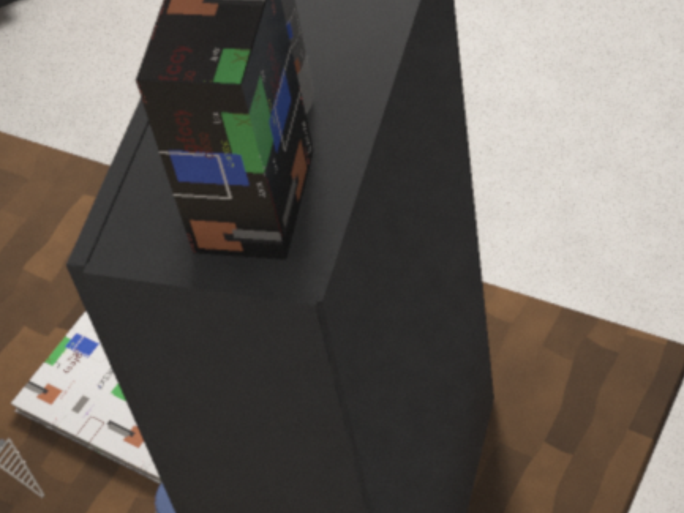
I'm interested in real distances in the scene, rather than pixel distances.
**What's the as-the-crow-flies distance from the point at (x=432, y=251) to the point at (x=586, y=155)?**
approximately 1.617 m

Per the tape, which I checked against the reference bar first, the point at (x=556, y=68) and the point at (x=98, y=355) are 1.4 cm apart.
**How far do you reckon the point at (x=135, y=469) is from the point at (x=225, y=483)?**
approximately 0.526 m

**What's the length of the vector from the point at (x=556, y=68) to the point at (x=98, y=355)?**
About 1.45 m, going by the photo. Is 1.4 cm a typo?

